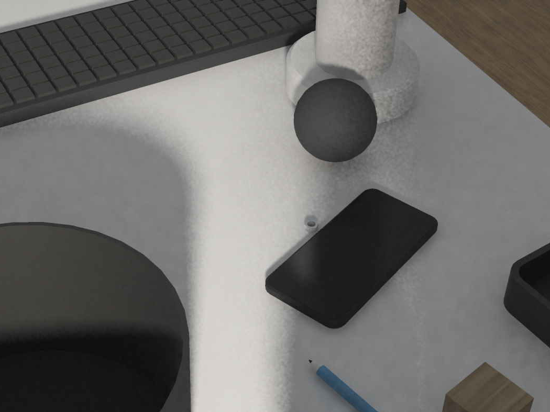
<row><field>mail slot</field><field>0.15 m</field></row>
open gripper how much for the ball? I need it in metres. ~0.068 metres
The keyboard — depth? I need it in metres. ~0.922 metres
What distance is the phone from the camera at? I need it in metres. ~0.739 metres
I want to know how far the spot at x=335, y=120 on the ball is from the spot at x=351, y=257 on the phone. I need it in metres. ~0.118 metres
